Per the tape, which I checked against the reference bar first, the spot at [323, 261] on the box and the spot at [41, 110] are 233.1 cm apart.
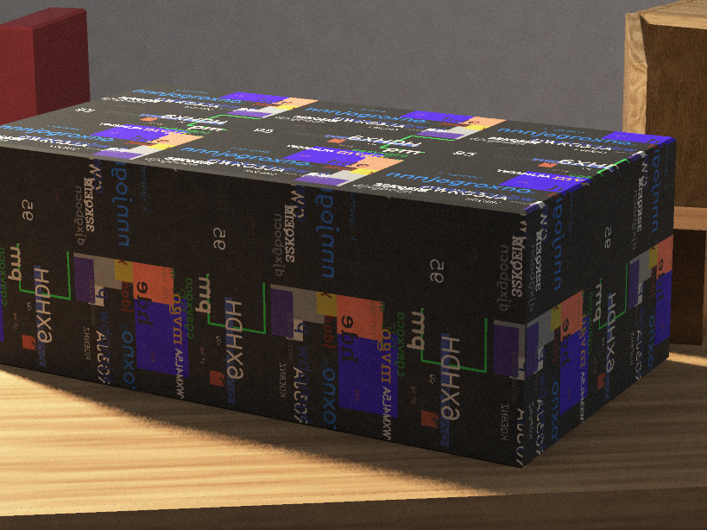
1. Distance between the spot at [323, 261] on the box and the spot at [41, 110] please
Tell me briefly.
233.1 cm, going by the figure you gave.
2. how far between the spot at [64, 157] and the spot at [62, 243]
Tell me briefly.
Straight line: 2.7 cm.
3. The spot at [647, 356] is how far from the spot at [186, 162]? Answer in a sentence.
I get 15.1 cm.
